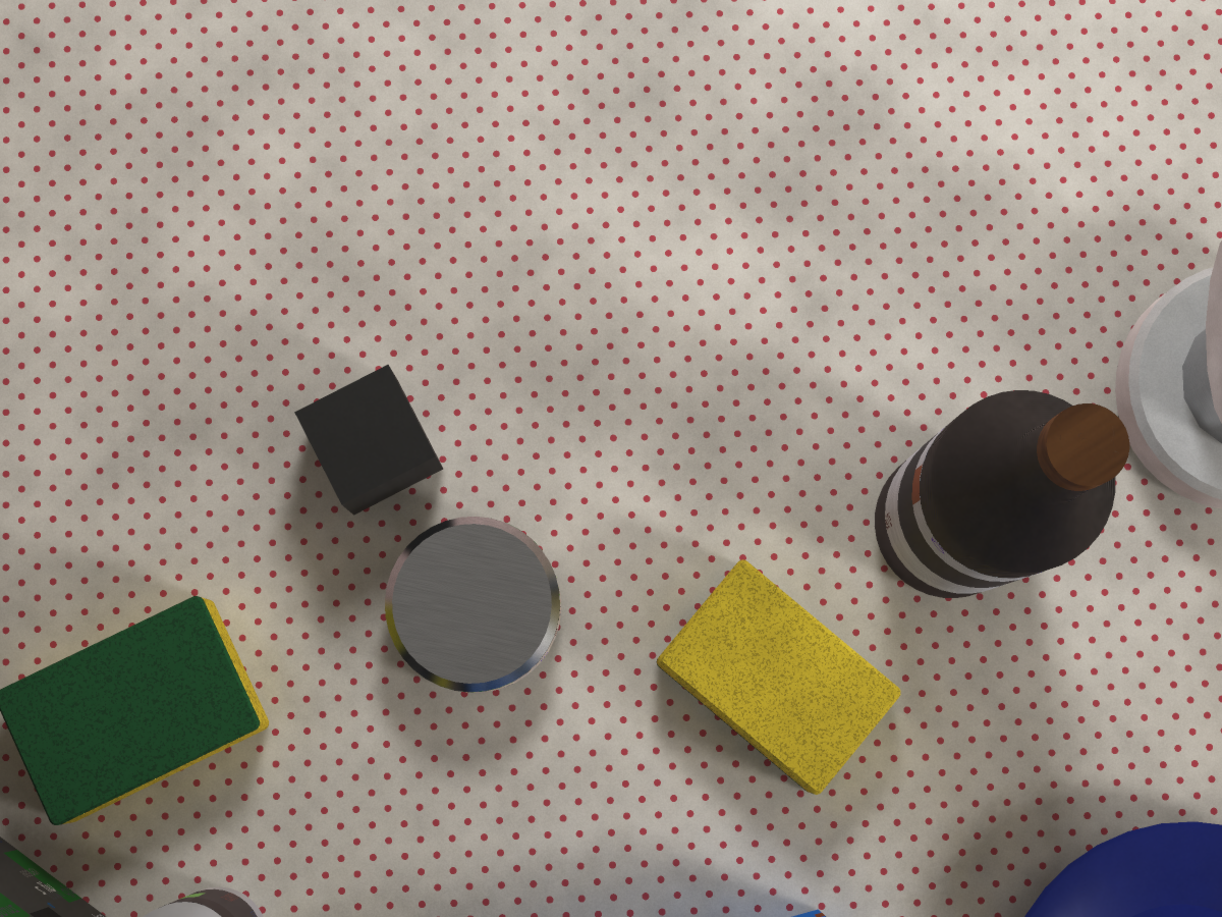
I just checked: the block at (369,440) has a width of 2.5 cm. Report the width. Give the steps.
Physical span = 2.5 cm (your figure)
No estimate is needed, so the answer is 2.5 cm.
